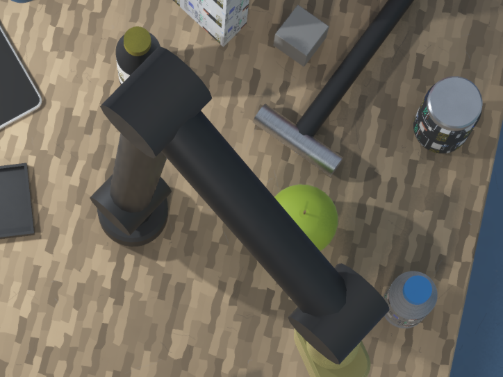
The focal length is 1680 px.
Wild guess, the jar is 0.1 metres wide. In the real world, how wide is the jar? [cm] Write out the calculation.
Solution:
Depth: about 186.1 cm
Edge pixels: (422, 102), (473, 127)
Span in pixels = sqrt((473 - 422)^2 + (127 - 102)^2) = 57 px
True span = depth * span in pixels / focal length = 186.1 * 57 / 1680 = 6.3 cm
